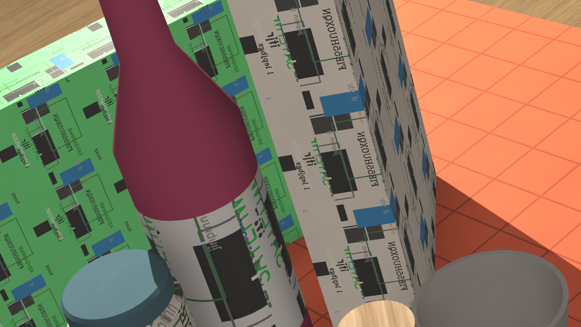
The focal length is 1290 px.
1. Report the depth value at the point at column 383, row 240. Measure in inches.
It's about 29.1 inches away.
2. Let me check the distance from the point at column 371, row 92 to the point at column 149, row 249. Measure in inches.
Approximately 8.9 inches.
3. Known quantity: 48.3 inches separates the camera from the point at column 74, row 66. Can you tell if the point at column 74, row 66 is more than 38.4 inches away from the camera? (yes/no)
yes
